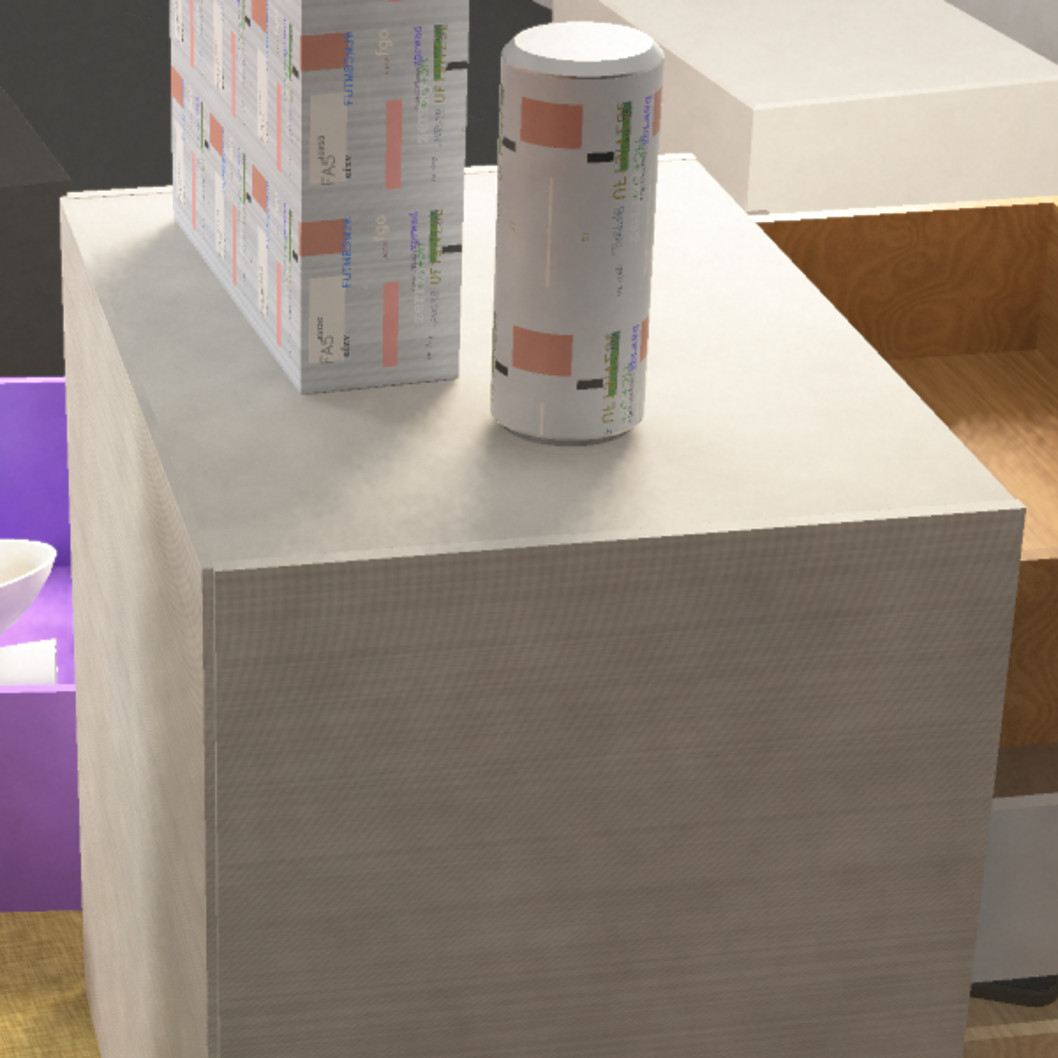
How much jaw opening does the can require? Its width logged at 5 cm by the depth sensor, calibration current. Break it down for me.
True size ~ 5.0 cm (your figure)
Answer: 5.0 cm
